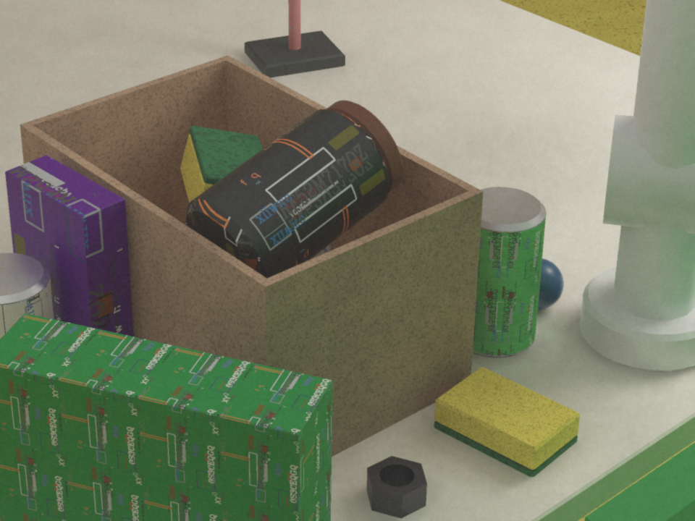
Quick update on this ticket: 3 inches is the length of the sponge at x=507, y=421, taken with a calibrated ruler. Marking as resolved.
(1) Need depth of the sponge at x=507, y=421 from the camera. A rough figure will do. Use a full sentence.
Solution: In camera coordinates, the sponge at x=507, y=421 has a depth of 38 inches.
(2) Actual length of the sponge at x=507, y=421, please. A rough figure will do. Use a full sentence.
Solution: The true length of the sponge at x=507, y=421, not its pixel size, is 3 inches.
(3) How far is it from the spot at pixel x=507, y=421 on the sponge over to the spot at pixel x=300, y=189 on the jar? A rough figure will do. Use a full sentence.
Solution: The Euclidean distance from the spot at pixel x=507, y=421 on the sponge to the spot at pixel x=300, y=189 on the jar measures 7 inches.
